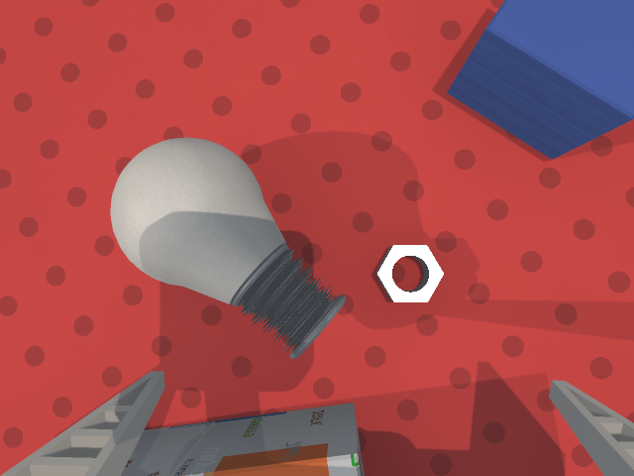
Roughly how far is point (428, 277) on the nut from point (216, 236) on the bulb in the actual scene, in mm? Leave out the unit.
72
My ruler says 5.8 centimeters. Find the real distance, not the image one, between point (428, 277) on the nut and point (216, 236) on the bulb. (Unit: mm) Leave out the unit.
58
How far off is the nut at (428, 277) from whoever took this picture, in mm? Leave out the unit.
123
